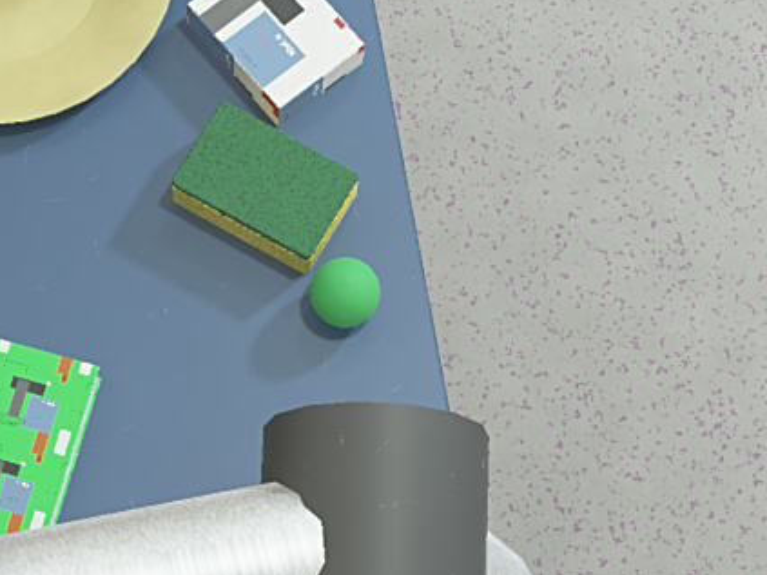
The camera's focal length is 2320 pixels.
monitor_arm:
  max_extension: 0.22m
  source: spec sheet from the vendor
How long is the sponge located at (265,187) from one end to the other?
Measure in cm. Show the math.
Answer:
Depth ≈ 143.4 cm
Edges: (192, 147), (335, 226)
Apparent size = √((335 - 192)² + (226 - 147)²) = 163 px
True size = depth · apparent size / focal length = 143.4 · 163 / 2320 = 10.1 cm
